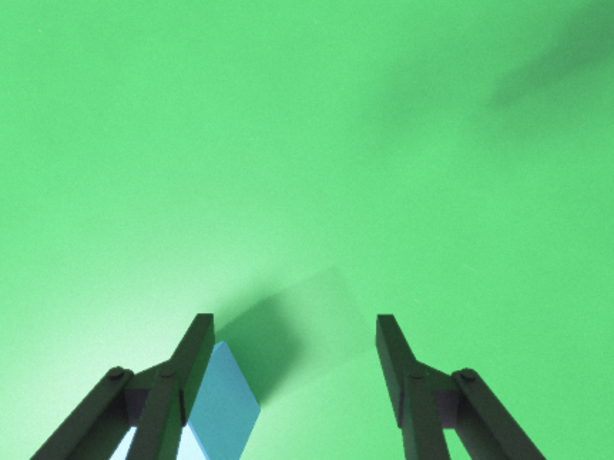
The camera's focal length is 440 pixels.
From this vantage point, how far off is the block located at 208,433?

0.238m

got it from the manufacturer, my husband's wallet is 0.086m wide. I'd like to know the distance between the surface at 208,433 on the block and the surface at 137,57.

0.235m

